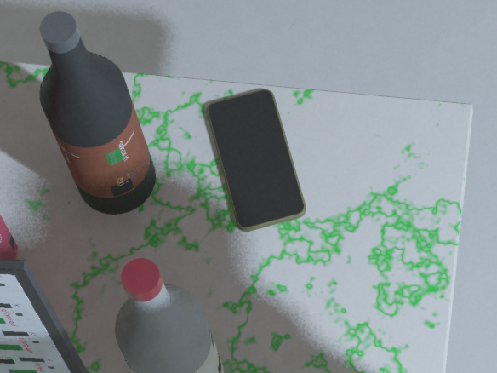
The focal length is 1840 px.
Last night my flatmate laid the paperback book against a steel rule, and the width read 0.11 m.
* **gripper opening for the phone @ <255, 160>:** 0.07 m
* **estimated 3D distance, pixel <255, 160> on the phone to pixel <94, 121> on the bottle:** 0.23 m
